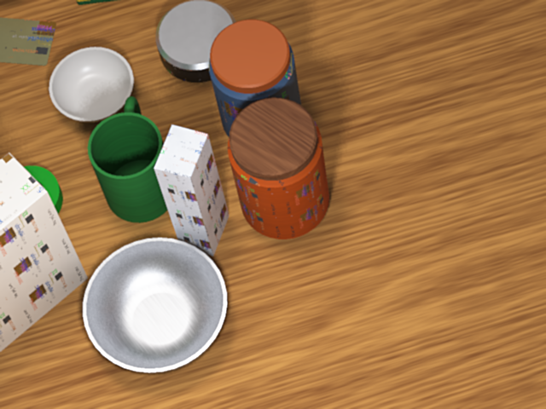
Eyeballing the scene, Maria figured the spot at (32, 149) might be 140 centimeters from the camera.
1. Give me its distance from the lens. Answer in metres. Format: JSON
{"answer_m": 1.72}
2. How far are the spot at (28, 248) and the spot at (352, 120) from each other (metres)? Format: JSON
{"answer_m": 0.37}
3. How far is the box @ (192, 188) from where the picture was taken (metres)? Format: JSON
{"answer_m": 1.52}
